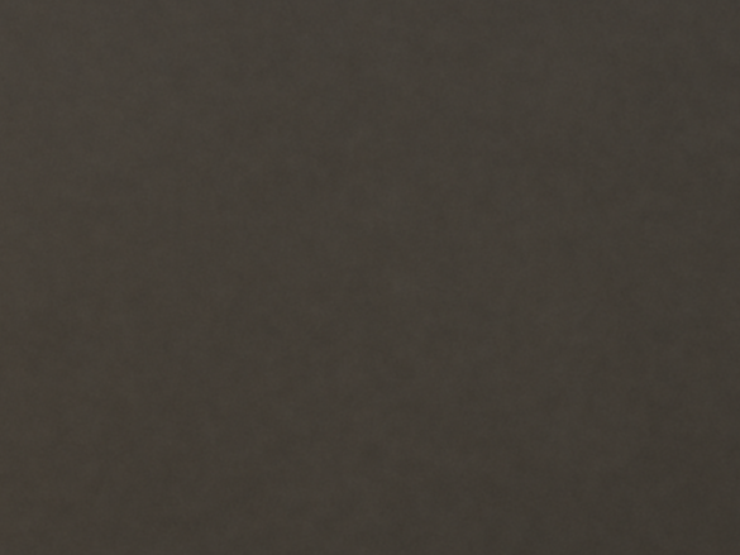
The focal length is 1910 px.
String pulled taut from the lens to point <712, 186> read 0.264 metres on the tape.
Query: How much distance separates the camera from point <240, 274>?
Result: It's 0.269 metres away.
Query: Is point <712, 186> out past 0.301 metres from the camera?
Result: no
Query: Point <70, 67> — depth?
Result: 0.263 metres.
